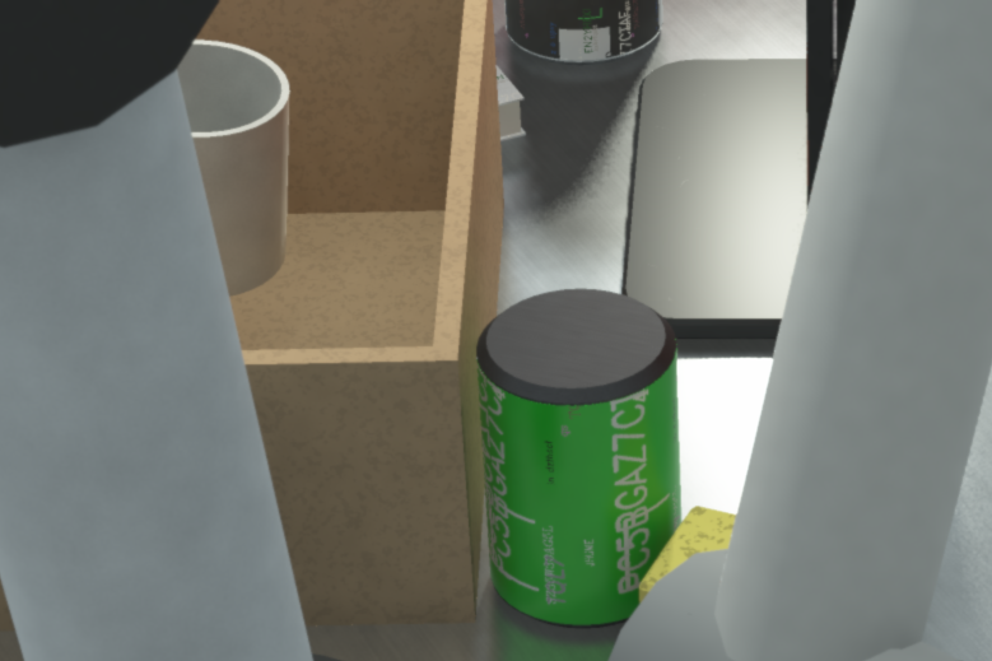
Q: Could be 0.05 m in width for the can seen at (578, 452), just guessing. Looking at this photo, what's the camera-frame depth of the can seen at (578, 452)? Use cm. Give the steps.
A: Physical size: about 7.3 cm
Edges: (483, 462), (679, 455)
Apparent size = sqrt((679 - 483)^2 + (462 - 455)^2) = 196 px
Focal length: about 3950 px
Distance from the camera = focal length * physical size / apparent size = 3950 * 7.3 / 196 = 147.1 cm
